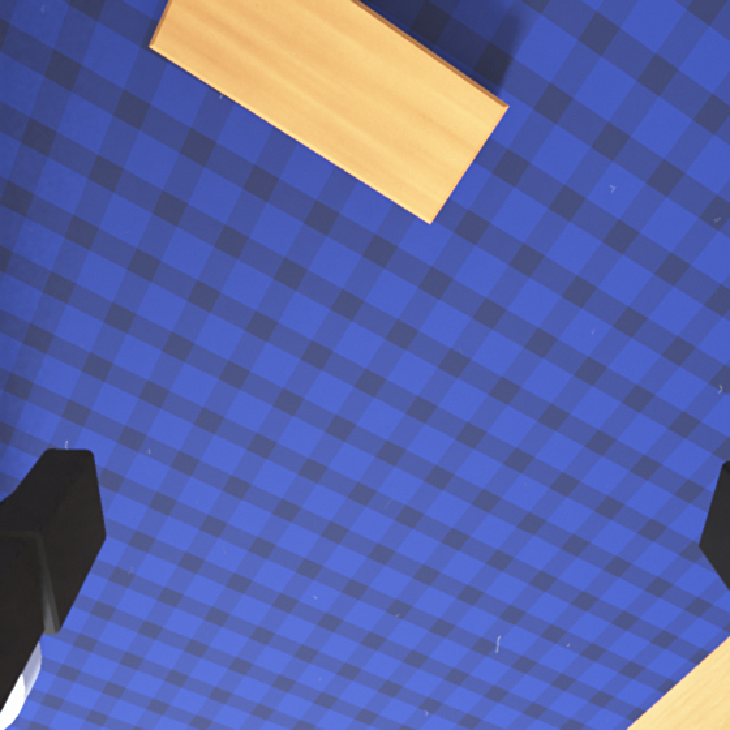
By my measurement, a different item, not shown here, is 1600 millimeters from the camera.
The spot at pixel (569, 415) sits 252 millimeters from the camera.
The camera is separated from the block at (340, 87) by 186 millimeters.
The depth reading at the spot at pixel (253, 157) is 214 millimeters.
